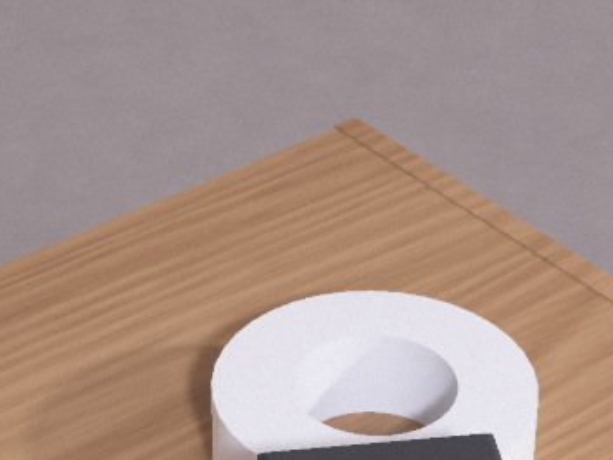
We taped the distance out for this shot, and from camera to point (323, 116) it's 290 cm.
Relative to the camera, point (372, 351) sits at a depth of 45.6 cm.
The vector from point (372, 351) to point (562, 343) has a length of 4.9 cm.
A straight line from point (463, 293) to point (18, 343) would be 9.5 cm long.
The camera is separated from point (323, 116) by 290 cm.
